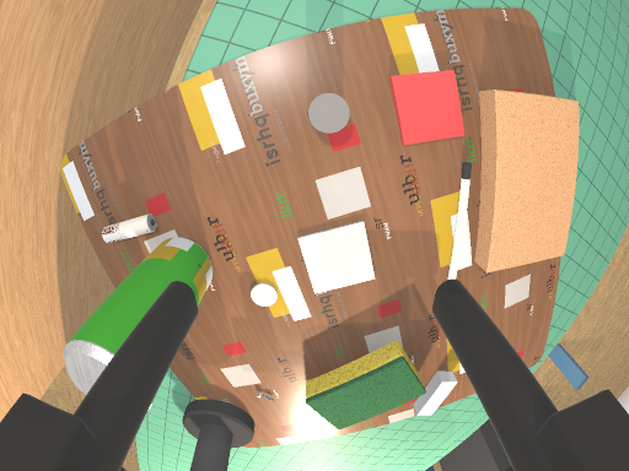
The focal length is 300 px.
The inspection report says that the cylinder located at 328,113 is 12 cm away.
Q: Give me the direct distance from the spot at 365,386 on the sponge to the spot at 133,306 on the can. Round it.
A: 16 cm
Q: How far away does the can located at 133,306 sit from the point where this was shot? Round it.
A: Depth: 10 cm.
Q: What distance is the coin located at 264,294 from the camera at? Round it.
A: Depth: 18 cm.
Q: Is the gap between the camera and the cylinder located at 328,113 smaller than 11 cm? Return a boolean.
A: false
